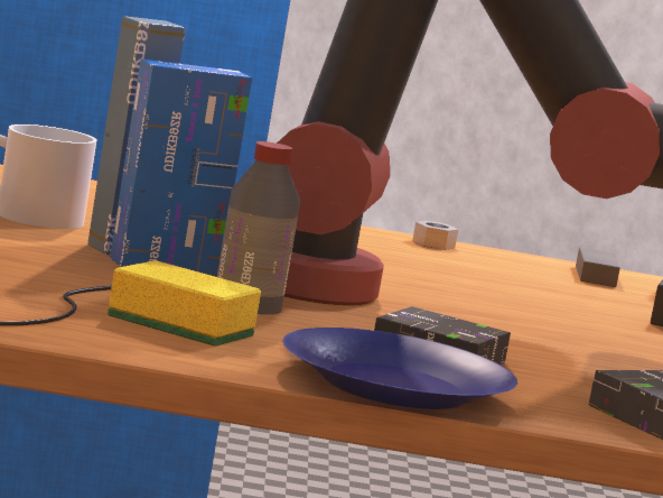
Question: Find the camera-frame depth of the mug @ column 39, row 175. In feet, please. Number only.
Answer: 6.7

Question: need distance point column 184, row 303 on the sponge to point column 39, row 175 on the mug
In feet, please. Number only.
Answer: 1.2

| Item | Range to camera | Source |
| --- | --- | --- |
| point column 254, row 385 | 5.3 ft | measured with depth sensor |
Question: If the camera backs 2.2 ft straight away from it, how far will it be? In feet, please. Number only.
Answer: 7.5

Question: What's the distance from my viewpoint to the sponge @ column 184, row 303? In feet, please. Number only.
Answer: 5.6

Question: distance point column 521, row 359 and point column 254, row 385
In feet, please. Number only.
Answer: 1

